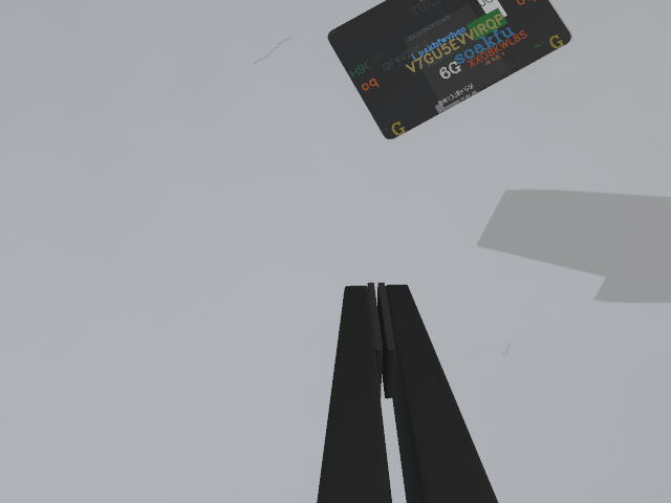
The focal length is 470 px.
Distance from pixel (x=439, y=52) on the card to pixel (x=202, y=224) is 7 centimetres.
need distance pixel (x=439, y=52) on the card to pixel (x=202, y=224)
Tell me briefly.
It comes to 7 centimetres.
